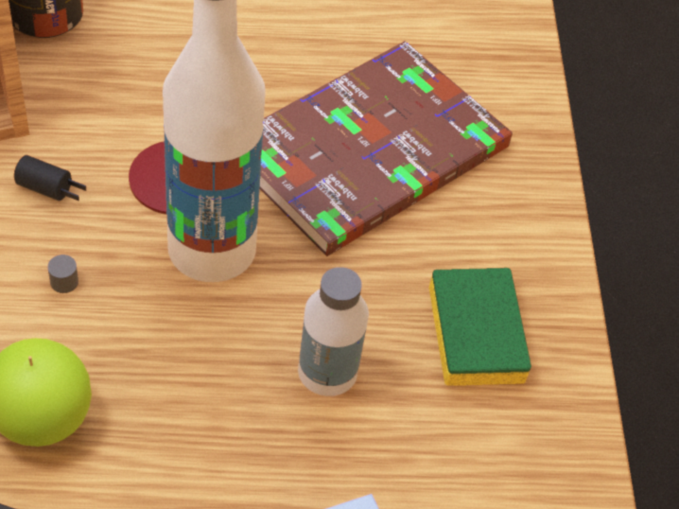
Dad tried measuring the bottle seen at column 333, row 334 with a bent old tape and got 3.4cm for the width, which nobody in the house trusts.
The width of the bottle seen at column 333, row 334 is 4.7cm.
